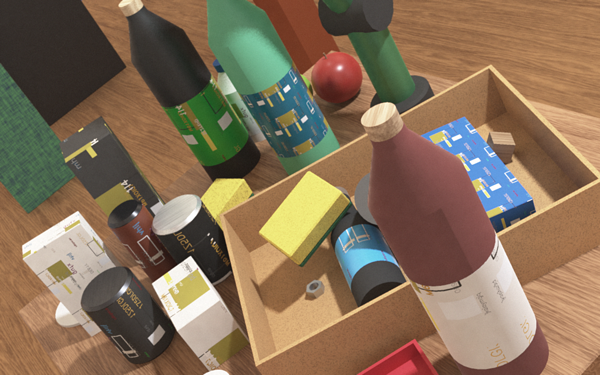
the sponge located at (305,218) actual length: 10 centimeters
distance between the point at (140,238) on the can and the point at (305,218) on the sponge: 25 centimeters
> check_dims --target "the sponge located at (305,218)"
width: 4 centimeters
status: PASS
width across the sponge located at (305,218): 4 centimeters
